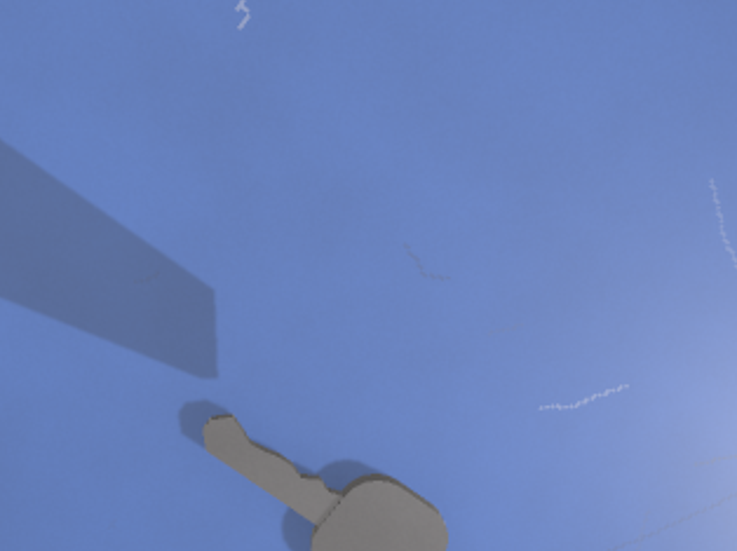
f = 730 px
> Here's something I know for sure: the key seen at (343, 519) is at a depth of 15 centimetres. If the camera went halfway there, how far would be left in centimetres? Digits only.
7.5
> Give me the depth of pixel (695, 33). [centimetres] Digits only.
14.2
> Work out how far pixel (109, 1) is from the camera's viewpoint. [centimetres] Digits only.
12.6
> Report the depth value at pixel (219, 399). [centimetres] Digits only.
14.4
